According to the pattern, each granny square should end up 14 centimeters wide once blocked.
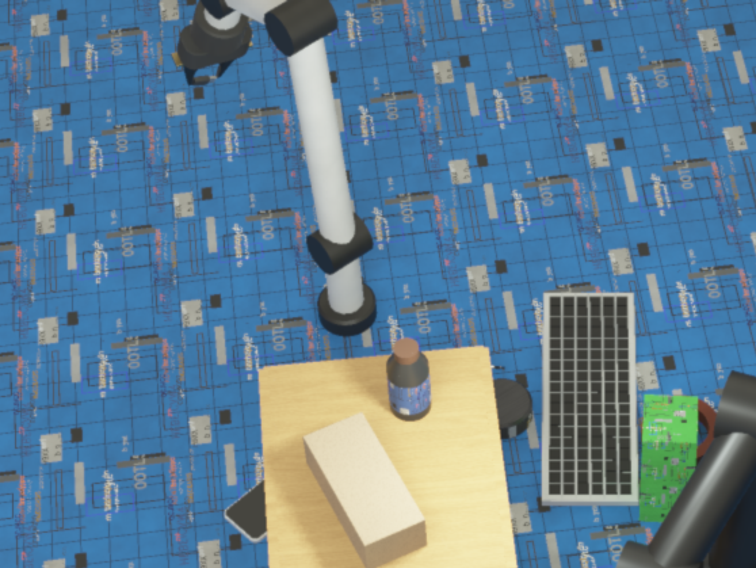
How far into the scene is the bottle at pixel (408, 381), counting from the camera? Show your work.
Real size ≈ 4.8 cm
Endpoints: (388, 381), (429, 377)
Size in pixels = √((429 - 388)² + (381 - 377)²) = 41 px
Focal length ≈ 2410 px
Distance = focal length × real size / size in pixels = 2410 × 4.8 / 41 = 282.1 cm
